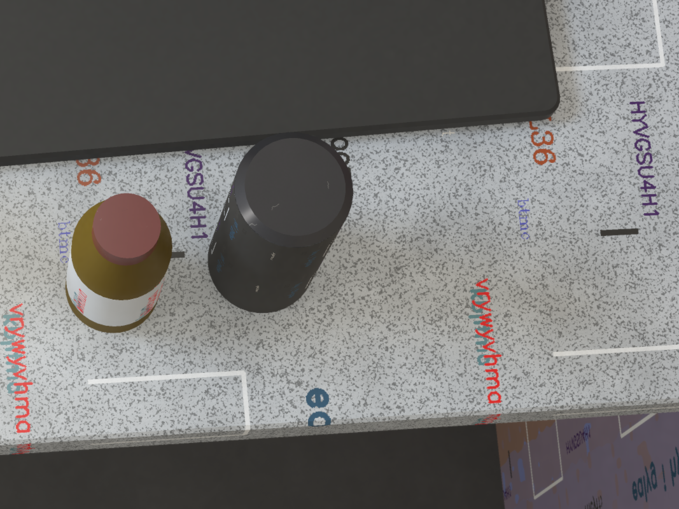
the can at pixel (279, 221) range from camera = 1066 millimeters
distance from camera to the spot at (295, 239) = 1067 millimeters
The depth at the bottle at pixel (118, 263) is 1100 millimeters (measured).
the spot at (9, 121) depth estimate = 1205 millimeters
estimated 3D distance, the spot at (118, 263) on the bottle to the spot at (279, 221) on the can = 78 millimeters
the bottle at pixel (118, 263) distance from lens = 1100 millimeters
